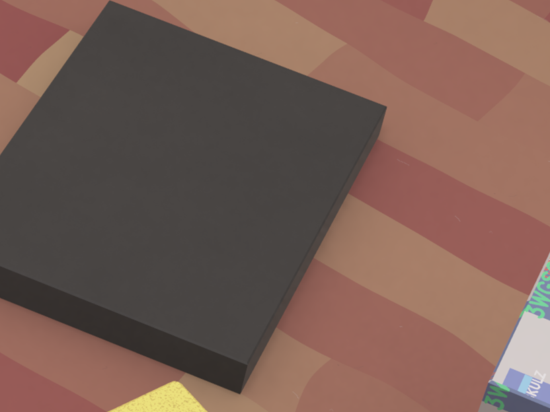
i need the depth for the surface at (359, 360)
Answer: 47.9 in
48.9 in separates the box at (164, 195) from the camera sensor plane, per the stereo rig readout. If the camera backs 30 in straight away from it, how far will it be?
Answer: 78.9 in
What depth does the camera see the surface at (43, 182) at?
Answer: 48.6 in
